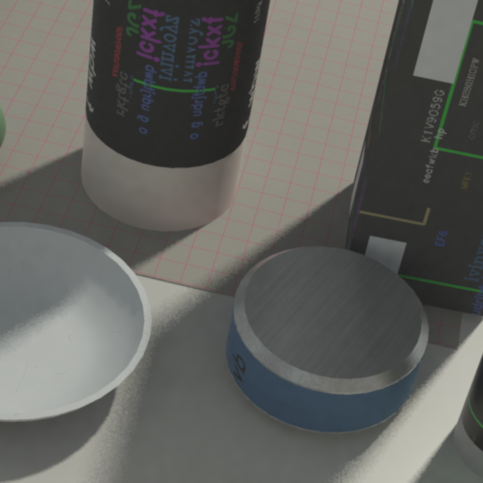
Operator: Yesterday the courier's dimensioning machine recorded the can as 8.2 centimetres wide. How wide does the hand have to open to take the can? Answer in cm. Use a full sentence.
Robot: The width of the can is 8.2 cm.
